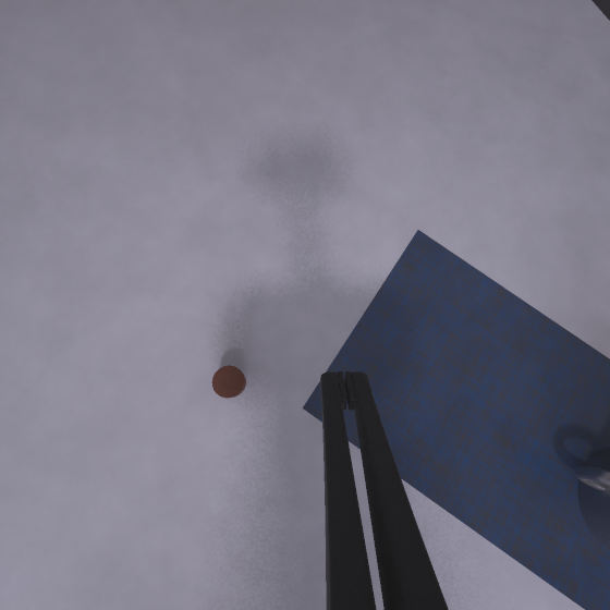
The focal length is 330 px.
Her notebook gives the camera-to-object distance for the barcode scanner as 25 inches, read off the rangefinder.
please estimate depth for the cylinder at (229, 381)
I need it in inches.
It's 9.9 inches away.
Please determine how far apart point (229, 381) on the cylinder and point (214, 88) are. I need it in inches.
The distance is about 12.1 inches.
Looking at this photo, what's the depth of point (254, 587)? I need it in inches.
9.8 inches from the camera.
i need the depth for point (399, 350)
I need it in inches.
The camera is 12.2 inches from point (399, 350).
